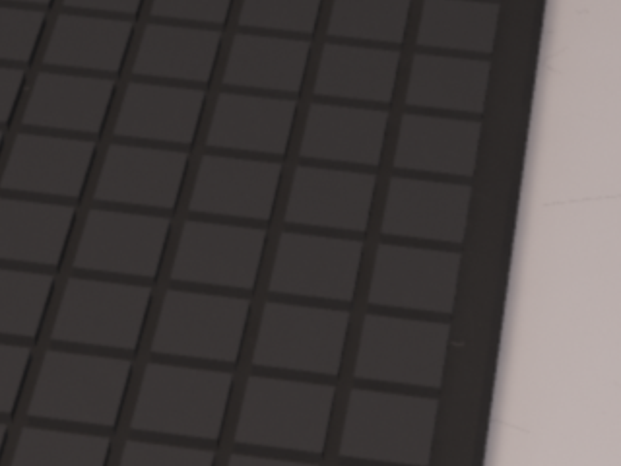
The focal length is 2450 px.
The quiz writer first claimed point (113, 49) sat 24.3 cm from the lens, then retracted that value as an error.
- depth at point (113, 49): 51.4 cm
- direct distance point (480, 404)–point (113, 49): 11.9 cm
